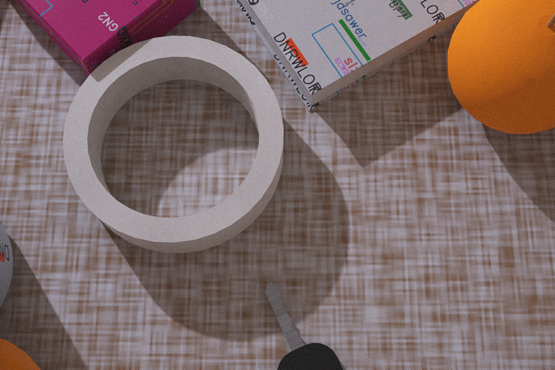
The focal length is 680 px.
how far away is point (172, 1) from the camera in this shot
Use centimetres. 32.4 cm.
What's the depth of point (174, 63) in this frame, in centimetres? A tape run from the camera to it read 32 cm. 32 cm.
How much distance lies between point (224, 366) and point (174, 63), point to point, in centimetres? 14 cm.
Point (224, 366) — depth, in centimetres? 29.8 cm.
